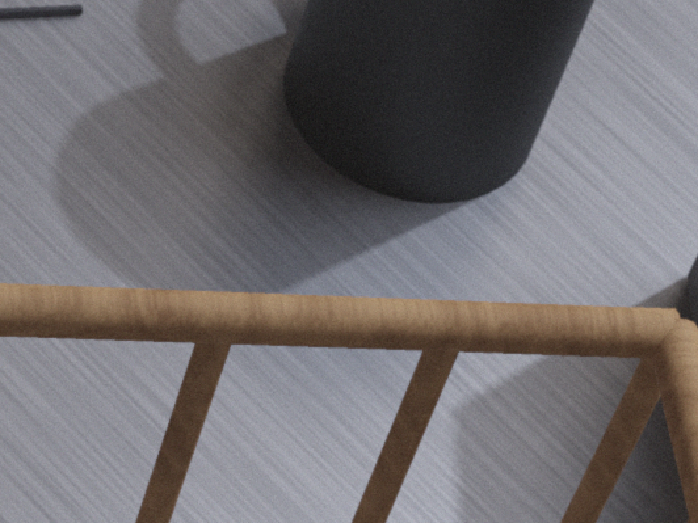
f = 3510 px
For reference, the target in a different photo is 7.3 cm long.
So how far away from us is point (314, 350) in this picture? 98.1 cm
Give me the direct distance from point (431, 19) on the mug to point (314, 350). 9.8 cm
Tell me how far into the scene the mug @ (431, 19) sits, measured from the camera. 96.9 cm
